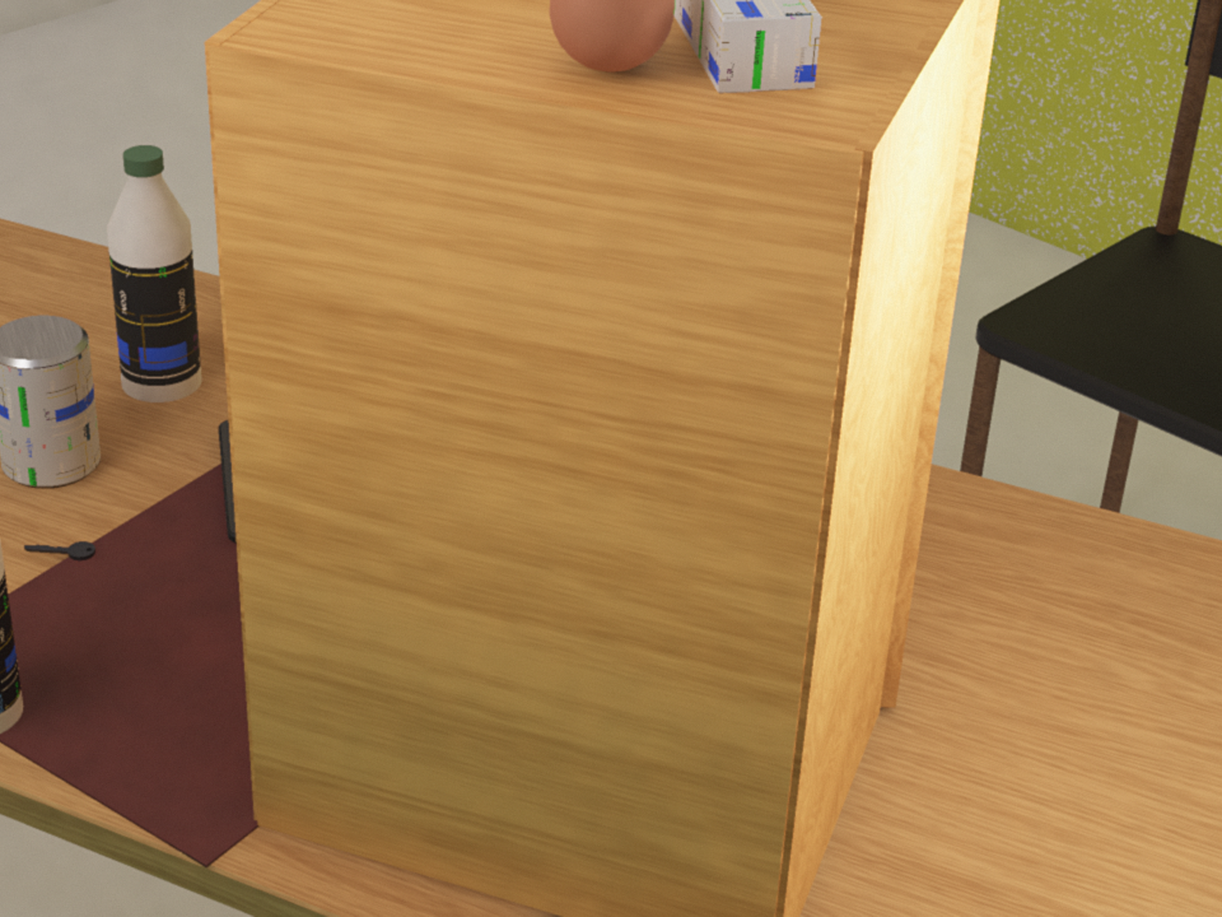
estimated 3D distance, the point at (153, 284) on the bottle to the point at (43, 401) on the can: 0.15m
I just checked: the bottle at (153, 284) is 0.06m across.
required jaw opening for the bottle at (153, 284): 0.06m
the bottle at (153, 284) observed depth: 1.56m
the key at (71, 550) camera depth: 1.44m
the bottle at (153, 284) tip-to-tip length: 0.2m
